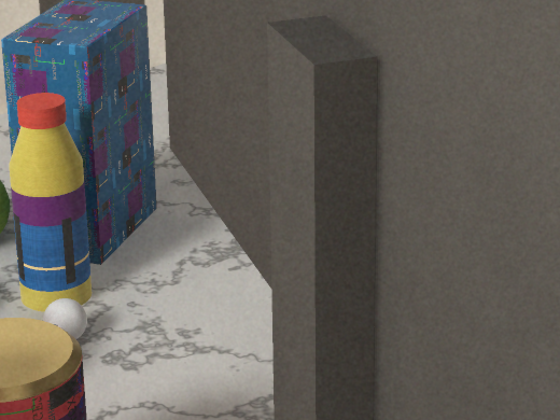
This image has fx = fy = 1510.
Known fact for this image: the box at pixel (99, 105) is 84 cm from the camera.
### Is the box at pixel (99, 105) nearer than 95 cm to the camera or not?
yes

